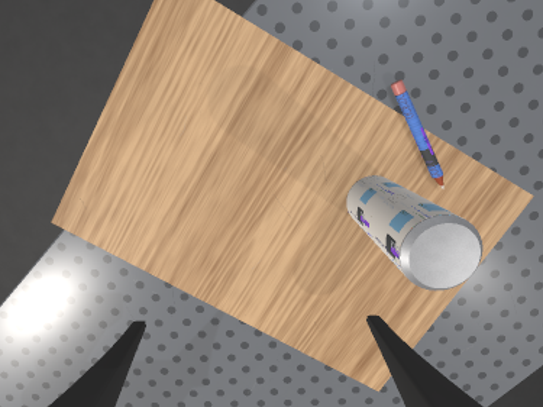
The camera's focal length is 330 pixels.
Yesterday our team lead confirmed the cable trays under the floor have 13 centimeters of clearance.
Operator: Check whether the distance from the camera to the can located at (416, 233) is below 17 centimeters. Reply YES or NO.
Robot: NO
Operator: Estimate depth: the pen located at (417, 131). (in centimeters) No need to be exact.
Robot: 32
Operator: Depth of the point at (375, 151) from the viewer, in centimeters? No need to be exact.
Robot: 34
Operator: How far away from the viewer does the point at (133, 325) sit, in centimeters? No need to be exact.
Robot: 15
